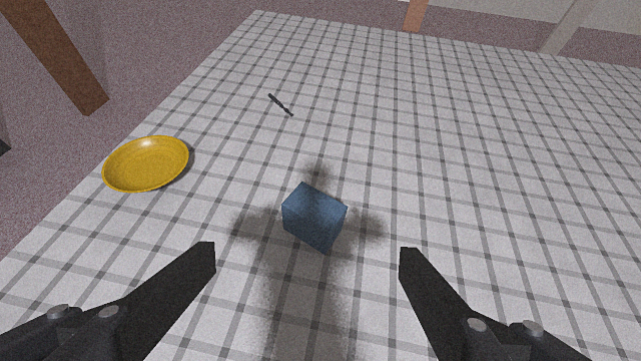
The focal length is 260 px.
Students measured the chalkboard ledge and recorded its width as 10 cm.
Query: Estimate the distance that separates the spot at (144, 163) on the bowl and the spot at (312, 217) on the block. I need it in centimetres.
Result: about 27.7 cm
